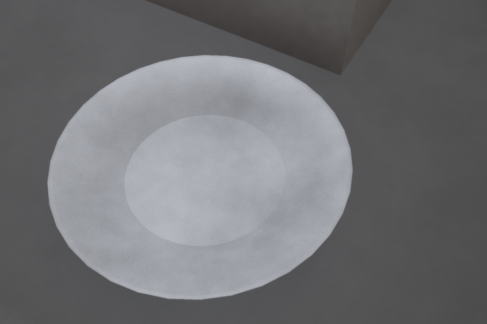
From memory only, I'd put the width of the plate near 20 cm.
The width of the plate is 17.2 cm.
